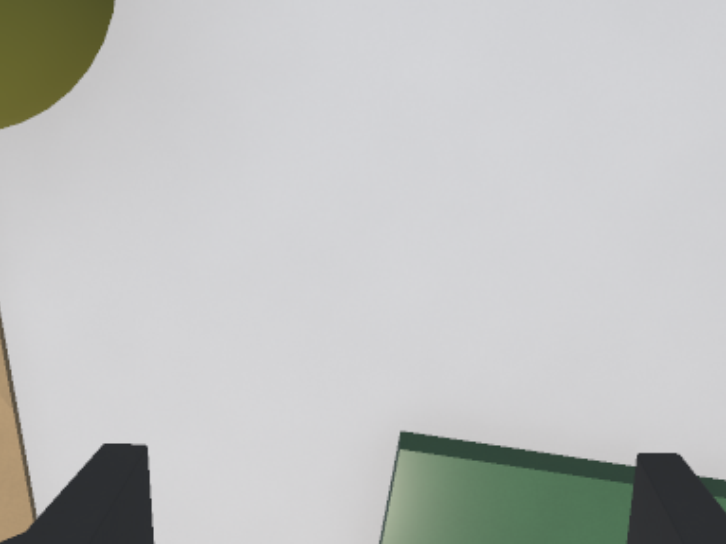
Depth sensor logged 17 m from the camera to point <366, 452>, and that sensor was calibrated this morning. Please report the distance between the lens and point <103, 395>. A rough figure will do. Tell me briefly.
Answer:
Maybe 17 centimetres.
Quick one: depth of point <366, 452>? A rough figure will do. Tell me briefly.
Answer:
It looks closer to 17 centimetres, so I'd double-check that 17 m.
